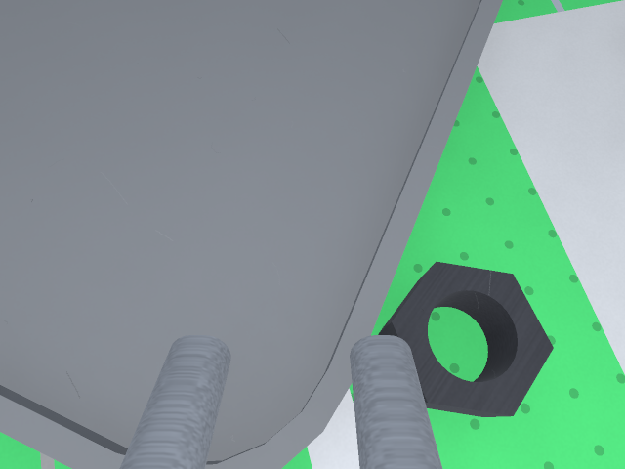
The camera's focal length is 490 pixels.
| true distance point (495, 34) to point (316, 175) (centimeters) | 8.3 |
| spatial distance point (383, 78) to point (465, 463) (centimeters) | 11 |
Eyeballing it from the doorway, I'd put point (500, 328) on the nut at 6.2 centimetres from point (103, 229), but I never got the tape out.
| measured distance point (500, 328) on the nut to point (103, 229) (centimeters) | 10.4 |
